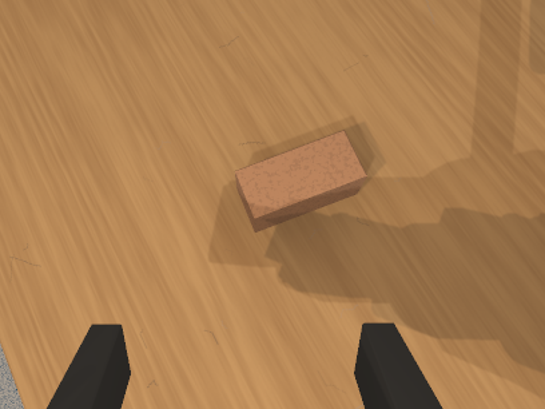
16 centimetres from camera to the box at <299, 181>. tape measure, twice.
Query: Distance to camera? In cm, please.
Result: 16 centimetres
